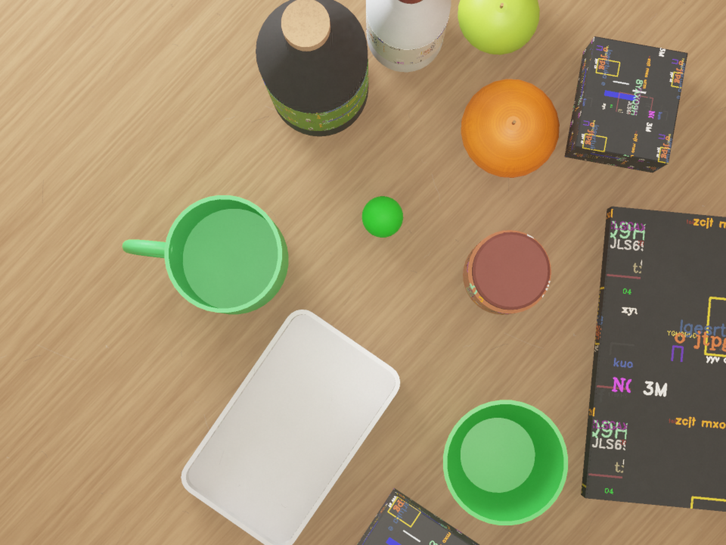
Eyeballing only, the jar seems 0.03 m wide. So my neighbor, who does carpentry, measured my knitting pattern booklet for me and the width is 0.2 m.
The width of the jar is 0.07 m.
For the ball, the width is 0.03 m.
